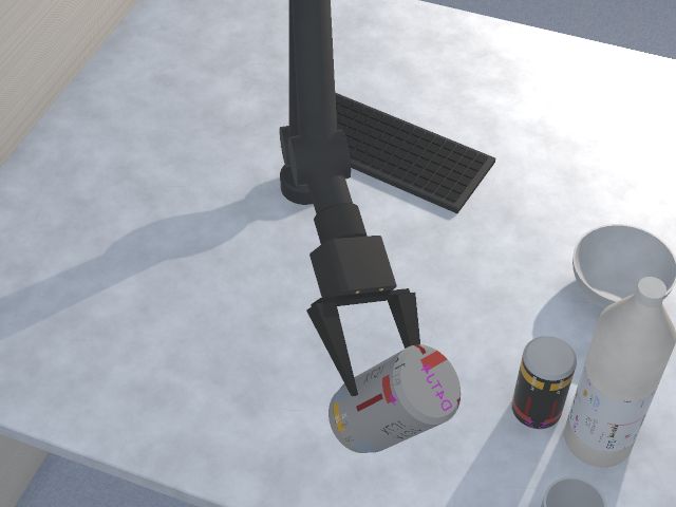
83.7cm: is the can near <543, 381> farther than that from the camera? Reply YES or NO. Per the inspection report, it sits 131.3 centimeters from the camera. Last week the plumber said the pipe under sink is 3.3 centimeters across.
YES
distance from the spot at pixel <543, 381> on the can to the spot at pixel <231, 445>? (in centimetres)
About 40.4cm
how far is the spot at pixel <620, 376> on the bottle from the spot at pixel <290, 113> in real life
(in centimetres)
About 59.7cm
